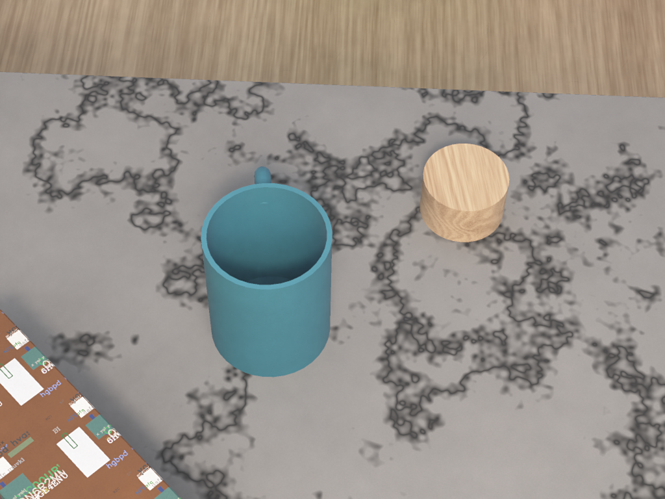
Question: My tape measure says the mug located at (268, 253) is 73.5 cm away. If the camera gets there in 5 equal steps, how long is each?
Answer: 14.7 cm

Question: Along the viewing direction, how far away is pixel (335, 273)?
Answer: 75.9 cm

